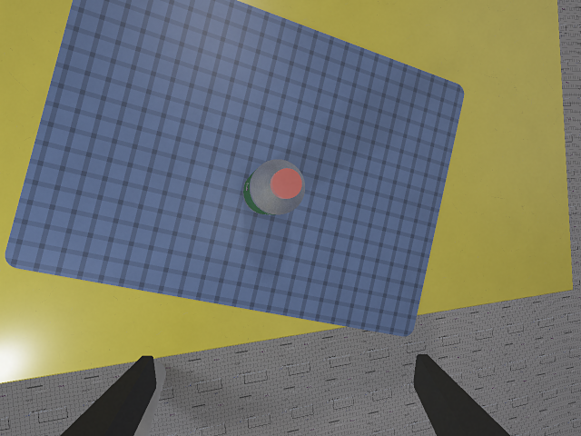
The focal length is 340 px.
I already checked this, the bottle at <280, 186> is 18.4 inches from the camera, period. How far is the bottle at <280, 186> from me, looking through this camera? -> 18.4 inches.
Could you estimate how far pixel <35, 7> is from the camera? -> 23.1 inches.
